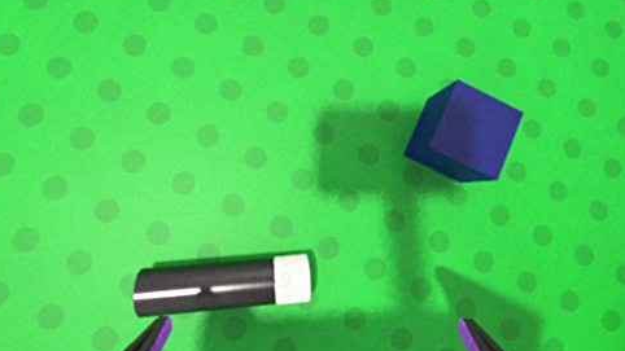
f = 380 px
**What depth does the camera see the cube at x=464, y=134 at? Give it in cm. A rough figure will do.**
It's roughly 14 cm from the lens.

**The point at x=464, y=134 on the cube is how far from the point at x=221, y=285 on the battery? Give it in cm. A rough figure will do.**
Roughly 11 cm in a straight line.

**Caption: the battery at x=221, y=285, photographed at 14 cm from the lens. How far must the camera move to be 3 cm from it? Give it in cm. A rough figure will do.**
That would be 11 cm.

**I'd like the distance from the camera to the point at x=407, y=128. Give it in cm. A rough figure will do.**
It's 17 cm away.

